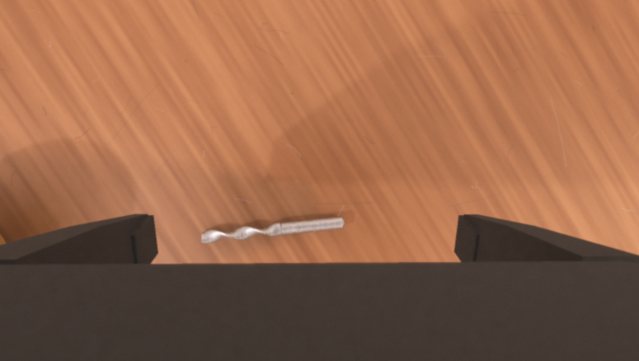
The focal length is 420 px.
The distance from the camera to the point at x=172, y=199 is 176 millimeters.
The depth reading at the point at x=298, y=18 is 177 millimeters.
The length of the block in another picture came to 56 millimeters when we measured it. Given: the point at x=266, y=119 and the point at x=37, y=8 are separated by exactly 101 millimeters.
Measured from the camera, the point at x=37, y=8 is 172 millimeters away.
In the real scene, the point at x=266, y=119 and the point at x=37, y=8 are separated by 101 millimeters, point to point.
